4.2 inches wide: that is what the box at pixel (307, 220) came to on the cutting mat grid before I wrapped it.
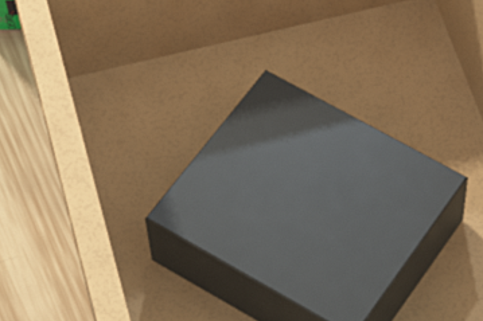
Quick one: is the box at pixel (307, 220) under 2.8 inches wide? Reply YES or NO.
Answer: NO
